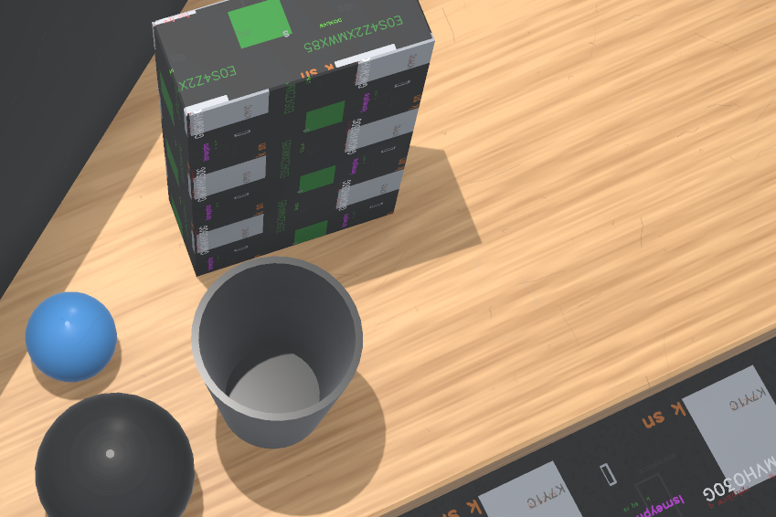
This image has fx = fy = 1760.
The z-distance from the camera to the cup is 79.3 centimetres.
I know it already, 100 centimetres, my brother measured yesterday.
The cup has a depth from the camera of 100 centimetres.
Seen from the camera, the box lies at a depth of 84.7 centimetres.
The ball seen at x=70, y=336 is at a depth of 95.2 centimetres.
